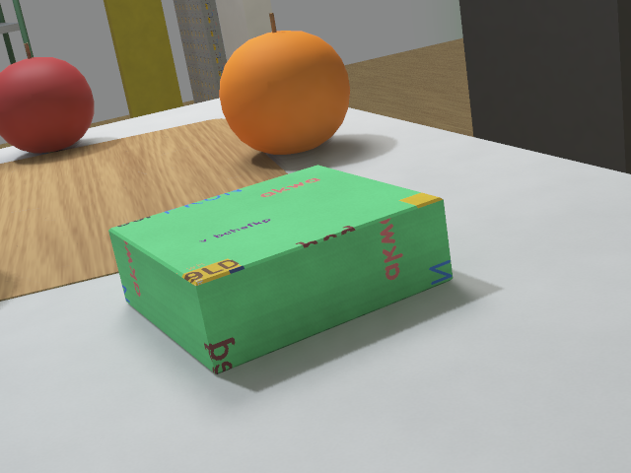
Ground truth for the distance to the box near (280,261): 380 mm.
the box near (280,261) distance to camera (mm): 380
